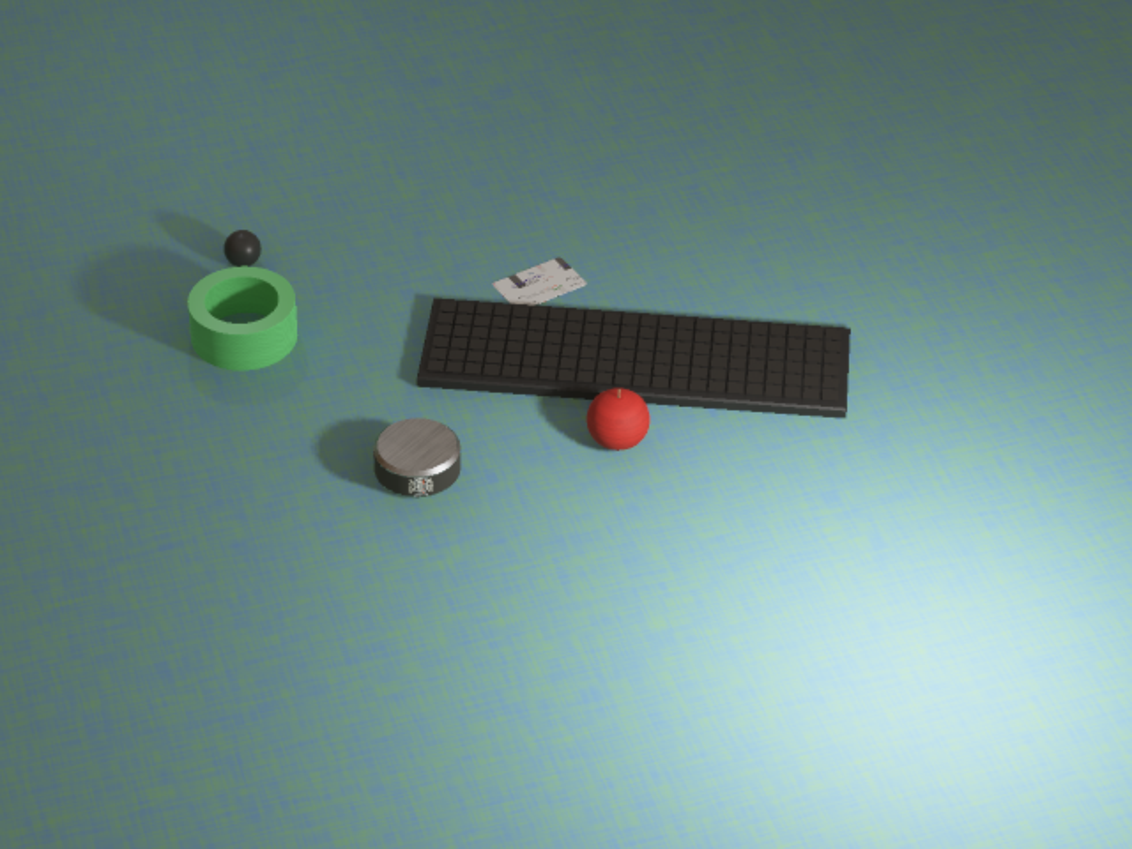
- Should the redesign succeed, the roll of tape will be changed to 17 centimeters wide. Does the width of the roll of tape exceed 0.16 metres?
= nope
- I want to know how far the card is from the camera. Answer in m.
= 3.18
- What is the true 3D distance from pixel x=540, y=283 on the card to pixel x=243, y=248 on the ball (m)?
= 0.31
